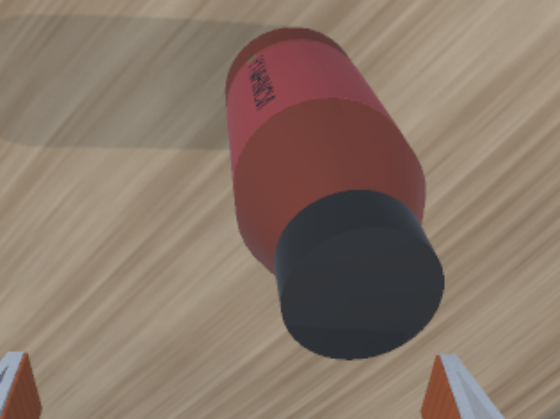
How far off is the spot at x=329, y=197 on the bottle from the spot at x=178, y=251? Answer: 125 mm
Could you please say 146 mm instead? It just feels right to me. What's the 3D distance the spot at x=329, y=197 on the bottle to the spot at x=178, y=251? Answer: 125 mm
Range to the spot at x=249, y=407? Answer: 277 mm
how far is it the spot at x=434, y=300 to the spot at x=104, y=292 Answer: 155 mm
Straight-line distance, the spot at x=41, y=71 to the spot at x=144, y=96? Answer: 34 mm
